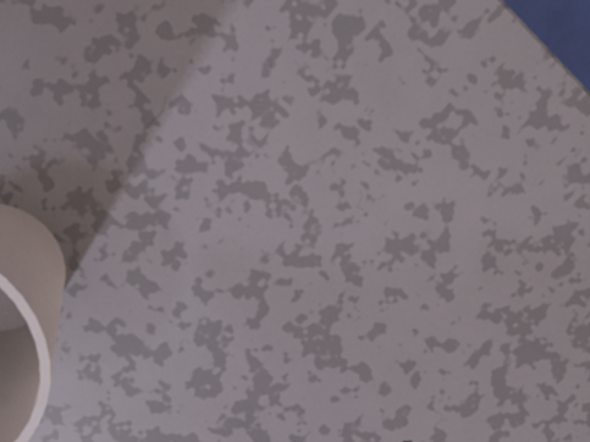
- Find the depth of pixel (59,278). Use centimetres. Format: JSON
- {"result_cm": 24.8}
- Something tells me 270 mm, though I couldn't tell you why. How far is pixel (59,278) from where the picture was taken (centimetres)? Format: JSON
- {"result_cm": 24.8}
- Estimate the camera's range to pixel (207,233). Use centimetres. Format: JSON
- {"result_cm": 28.1}
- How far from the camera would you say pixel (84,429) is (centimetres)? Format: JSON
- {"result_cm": 29.7}
